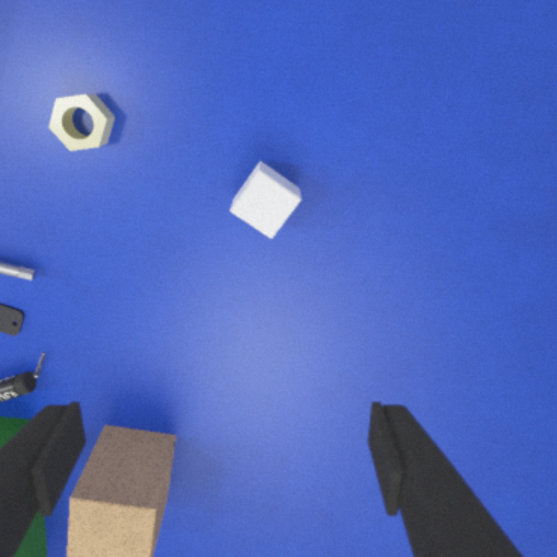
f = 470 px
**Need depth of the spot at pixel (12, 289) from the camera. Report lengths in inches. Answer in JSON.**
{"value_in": 13.6}

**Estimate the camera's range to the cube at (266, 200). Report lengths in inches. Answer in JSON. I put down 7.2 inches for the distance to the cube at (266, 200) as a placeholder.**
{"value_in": 11.3}

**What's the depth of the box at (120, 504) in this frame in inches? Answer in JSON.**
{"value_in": 13.2}

